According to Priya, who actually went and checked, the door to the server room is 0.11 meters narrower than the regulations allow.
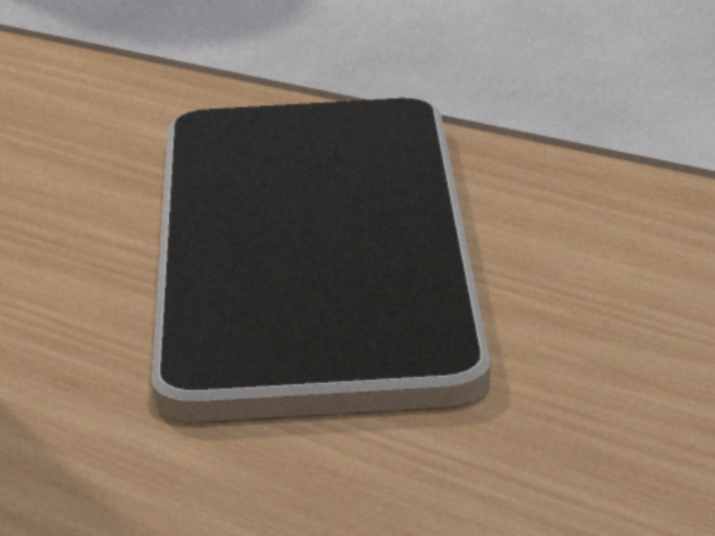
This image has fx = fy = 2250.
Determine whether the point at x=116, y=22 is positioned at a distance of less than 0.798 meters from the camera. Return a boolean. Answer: true
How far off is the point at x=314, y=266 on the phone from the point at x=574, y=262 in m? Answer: 0.063
